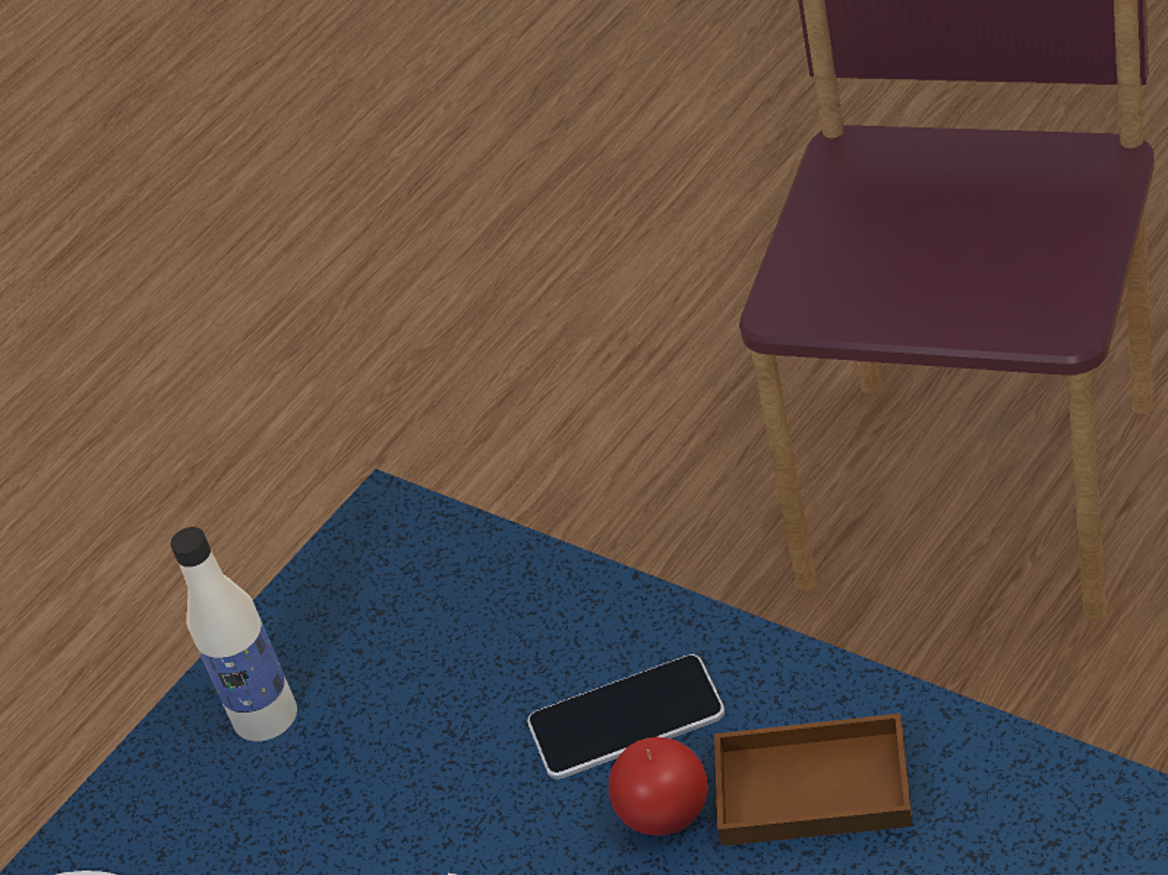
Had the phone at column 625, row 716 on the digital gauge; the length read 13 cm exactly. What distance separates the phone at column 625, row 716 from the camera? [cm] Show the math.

Physical size = 13.0 cm (your figure)
Edge pixels: (537, 748), (711, 684)
Apparent size = √((711 - 537)² + (748 - 684)²) = 185 px
Focal length ≈ 2450 px
Distance = focal length · physical size / apparent size = 2450 · 13.0 / 185 = 172.2 cm
